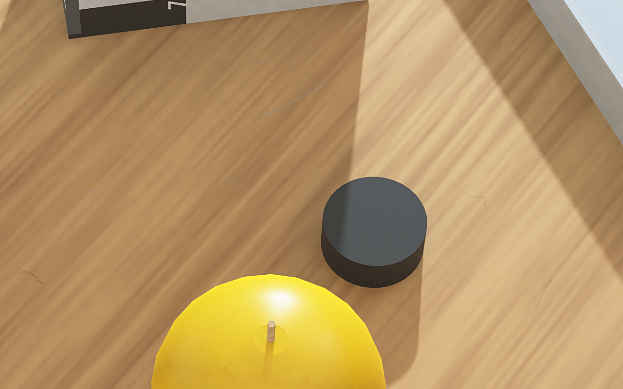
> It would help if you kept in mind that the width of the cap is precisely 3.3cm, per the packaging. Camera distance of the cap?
70.8cm
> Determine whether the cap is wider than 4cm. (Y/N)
N
